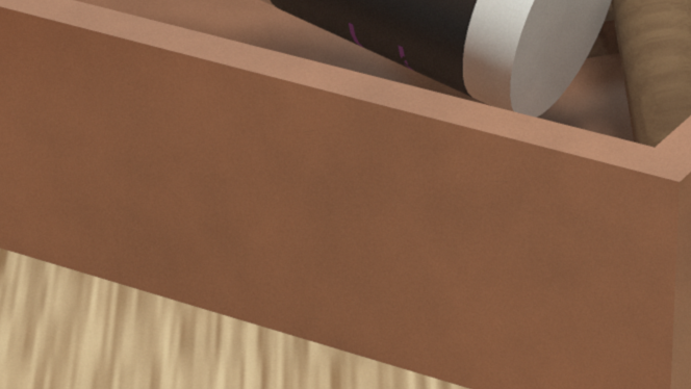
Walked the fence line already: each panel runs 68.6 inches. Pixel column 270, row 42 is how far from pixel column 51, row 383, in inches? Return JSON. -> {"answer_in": 8}
